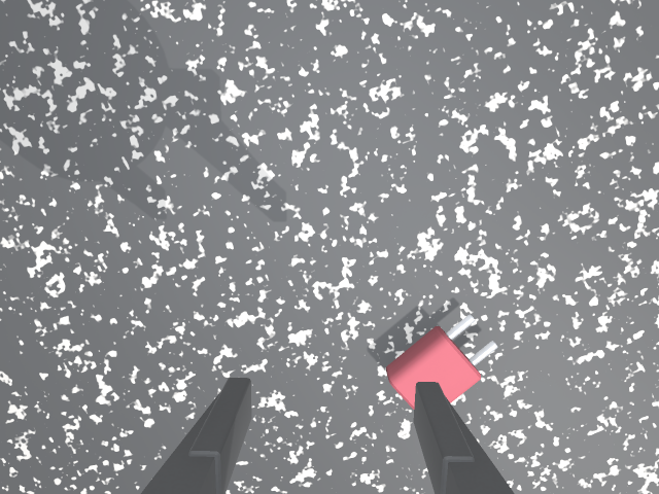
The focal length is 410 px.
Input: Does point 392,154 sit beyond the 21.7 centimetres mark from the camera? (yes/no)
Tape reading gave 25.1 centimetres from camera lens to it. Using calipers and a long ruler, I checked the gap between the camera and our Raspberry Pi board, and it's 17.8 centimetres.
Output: Yes
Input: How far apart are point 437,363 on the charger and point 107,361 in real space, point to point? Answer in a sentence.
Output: It comes to 21.4 centimetres.
